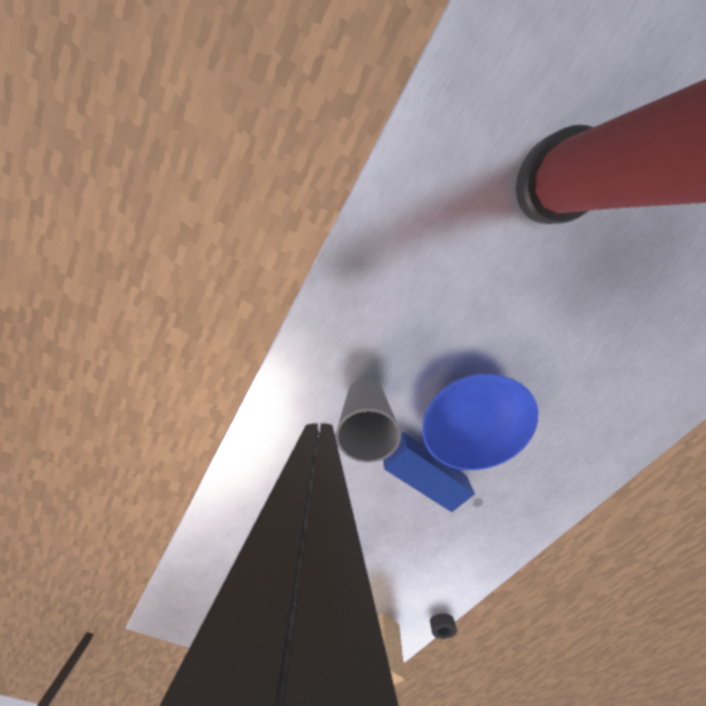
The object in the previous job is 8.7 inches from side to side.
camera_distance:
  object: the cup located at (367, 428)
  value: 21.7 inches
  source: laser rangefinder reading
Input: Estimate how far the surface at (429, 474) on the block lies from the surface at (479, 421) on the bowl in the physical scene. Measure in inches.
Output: I get 5.8 inches.
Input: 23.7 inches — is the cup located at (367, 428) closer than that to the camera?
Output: Yes
